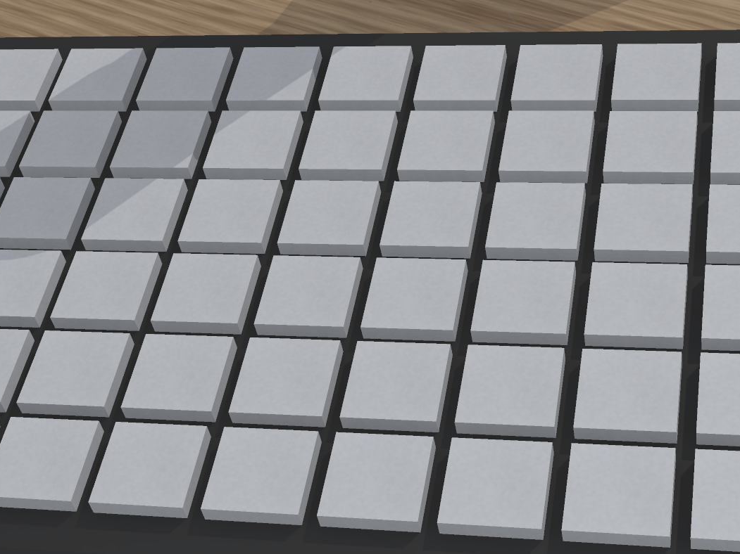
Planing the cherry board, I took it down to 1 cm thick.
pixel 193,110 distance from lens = 31.8 cm
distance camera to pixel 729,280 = 26.6 cm
